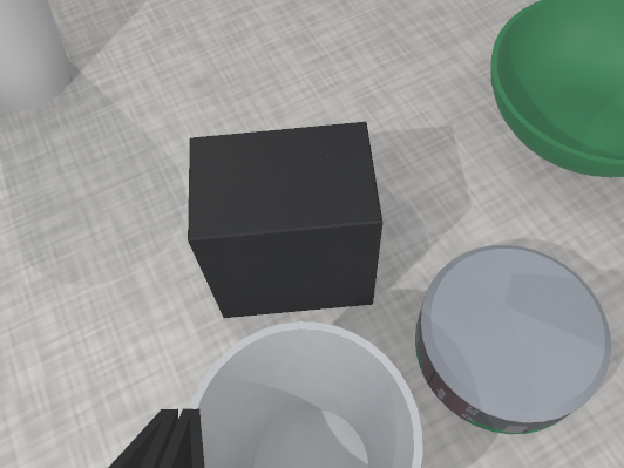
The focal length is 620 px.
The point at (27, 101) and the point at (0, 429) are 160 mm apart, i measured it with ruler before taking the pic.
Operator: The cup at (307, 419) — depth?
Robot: 233 mm
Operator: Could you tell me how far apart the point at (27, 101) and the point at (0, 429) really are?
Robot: 160 mm
